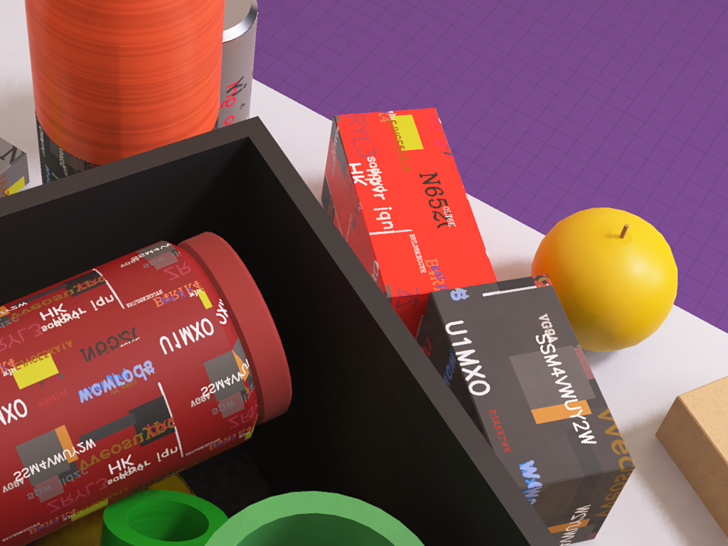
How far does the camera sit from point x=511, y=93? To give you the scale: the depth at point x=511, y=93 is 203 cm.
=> 203 cm
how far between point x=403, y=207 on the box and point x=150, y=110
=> 19 cm
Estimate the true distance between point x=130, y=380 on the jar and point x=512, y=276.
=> 39 cm
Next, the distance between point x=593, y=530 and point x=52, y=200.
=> 35 cm
